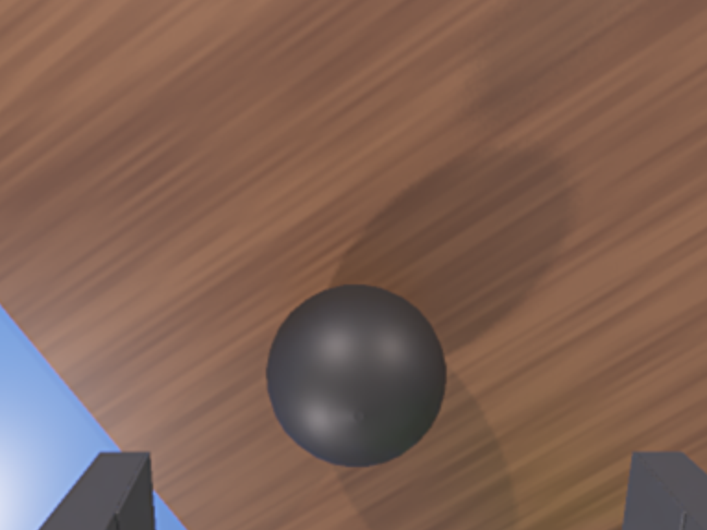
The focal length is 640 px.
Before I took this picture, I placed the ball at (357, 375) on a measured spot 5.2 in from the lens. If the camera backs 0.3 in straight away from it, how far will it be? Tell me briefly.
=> That comes to 5.5 in.
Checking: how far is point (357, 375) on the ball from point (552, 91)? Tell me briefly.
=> Measured point to point, point (357, 375) on the ball and point (552, 91) are 3.4 in apart.
